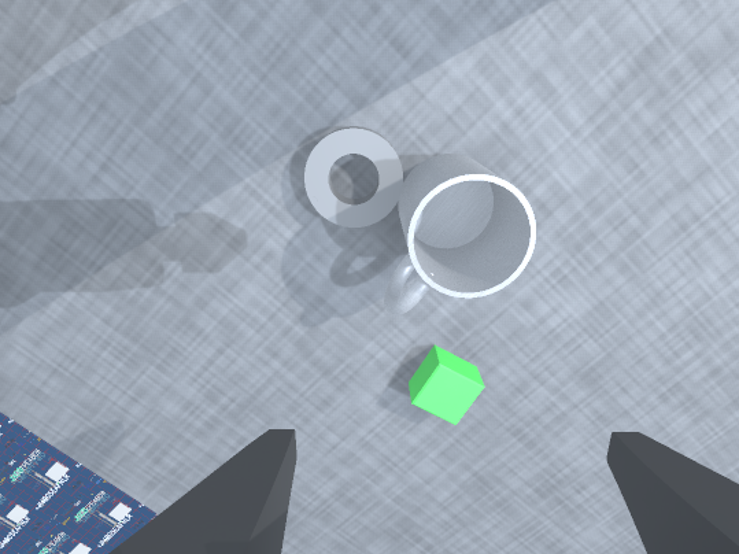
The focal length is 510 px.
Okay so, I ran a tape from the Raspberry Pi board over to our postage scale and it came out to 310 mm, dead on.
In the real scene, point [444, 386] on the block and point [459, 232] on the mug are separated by 108 mm, point to point.
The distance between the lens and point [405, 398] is 395 mm.
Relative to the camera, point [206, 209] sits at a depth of 342 mm.
